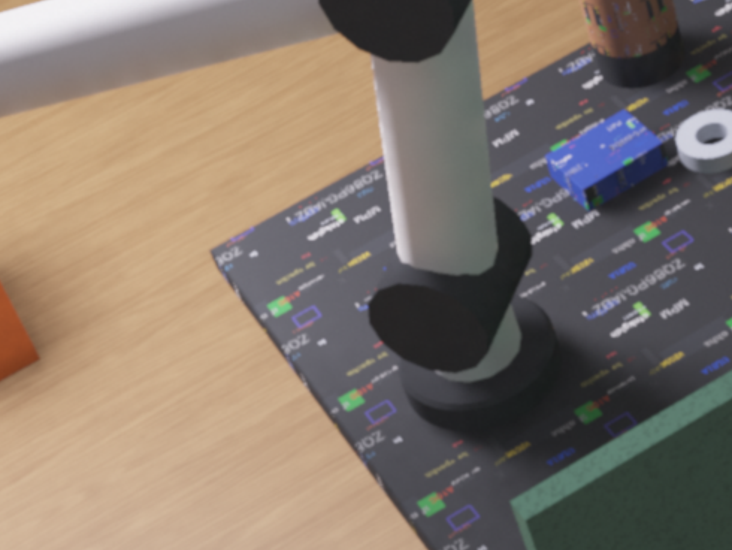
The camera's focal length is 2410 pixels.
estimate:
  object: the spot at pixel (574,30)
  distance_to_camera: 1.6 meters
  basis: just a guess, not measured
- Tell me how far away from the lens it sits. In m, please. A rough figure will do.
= 3.4
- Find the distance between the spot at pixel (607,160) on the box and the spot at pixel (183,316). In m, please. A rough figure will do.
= 1.1
